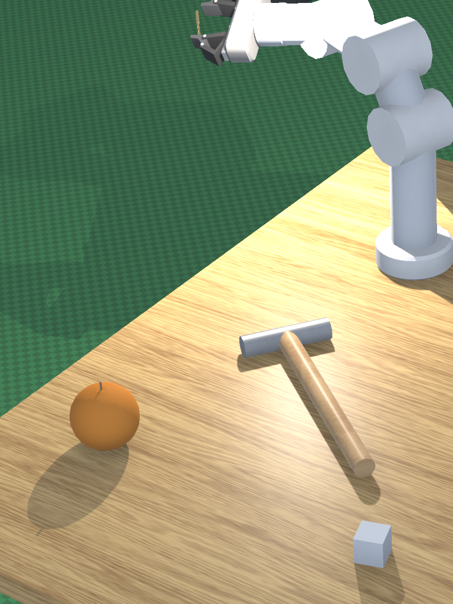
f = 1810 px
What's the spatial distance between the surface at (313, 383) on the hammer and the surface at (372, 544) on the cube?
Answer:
Around 0.3 meters
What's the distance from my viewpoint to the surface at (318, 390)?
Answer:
Around 2.06 meters
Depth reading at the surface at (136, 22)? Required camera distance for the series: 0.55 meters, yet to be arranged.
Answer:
Around 4.69 meters
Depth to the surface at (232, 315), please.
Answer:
Around 2.26 meters
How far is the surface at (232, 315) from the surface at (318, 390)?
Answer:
Around 0.24 meters
